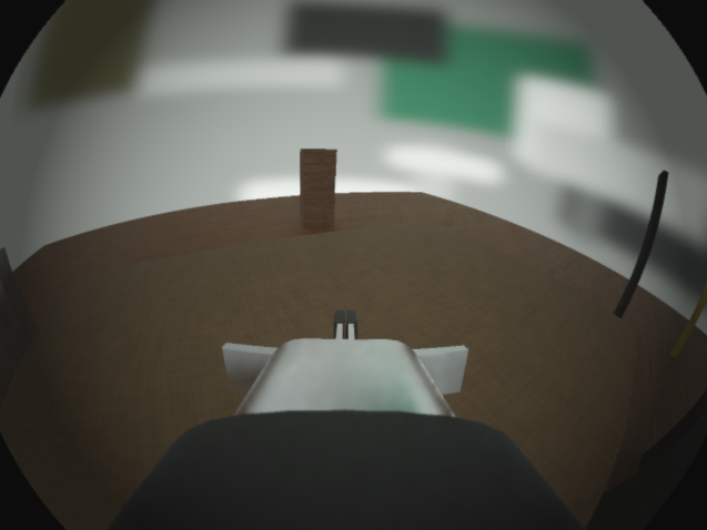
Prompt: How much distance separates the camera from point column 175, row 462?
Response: Point column 175, row 462 sits about 15 millimeters away.

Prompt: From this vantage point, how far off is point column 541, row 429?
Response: 137 millimeters, roughly.

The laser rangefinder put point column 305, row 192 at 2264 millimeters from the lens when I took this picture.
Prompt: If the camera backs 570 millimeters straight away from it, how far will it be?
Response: That would be 2834 millimeters.

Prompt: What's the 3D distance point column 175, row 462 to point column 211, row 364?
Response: Straight line: 218 millimeters.

